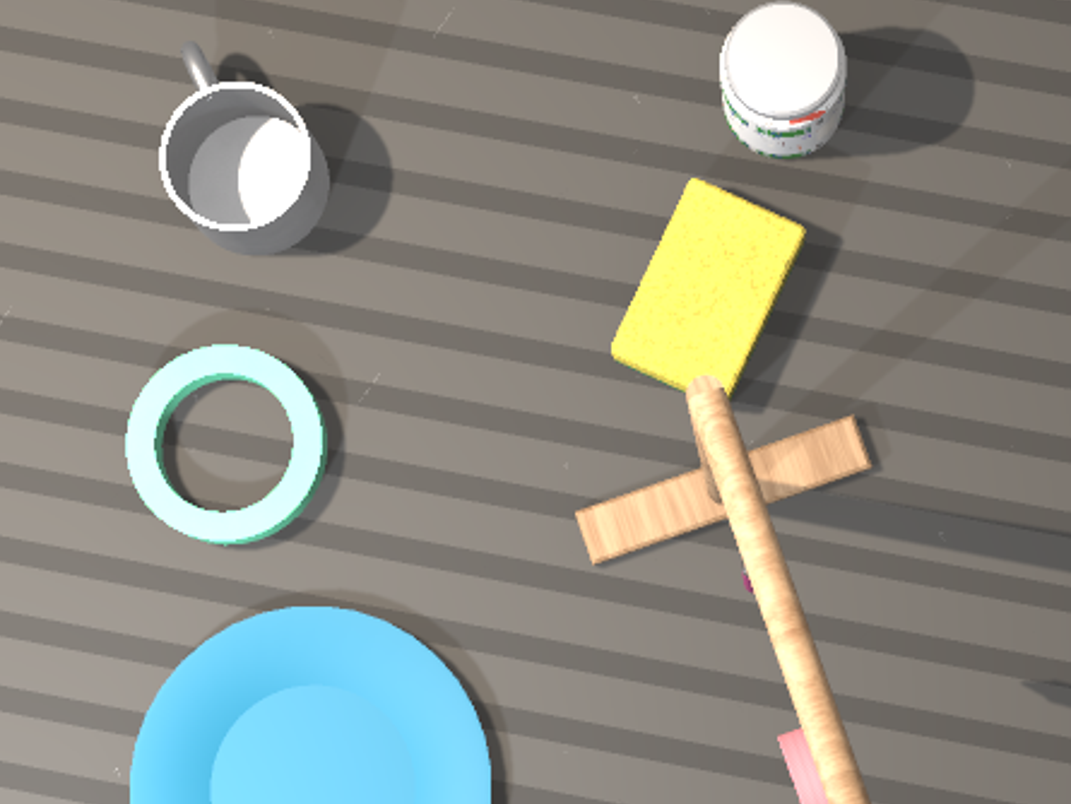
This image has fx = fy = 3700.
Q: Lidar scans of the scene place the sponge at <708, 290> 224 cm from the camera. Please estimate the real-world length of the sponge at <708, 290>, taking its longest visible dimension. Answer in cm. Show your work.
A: Distance from the camera = 224.0 cm, as given
Opposite edges: (665, 384), (750, 203)
Span in the image = √((750 − 665)² + (384 − 203)²) = 200 px
Actual span = distance from the camera × span in the image ÷ focal length = 224.0 × 200 ÷ 3700 = 12.1 cm
